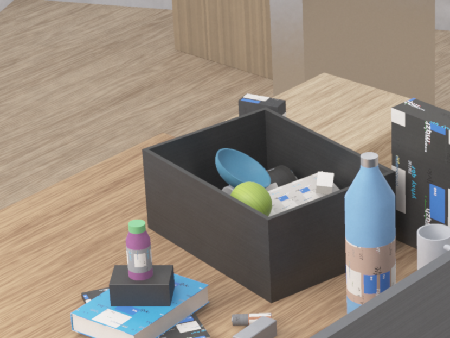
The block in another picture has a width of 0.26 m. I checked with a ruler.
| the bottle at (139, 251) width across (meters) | 0.04 |
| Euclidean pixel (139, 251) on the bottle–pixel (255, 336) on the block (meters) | 0.25 |
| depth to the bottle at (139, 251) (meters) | 3.32 |
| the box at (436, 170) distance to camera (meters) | 3.5 |
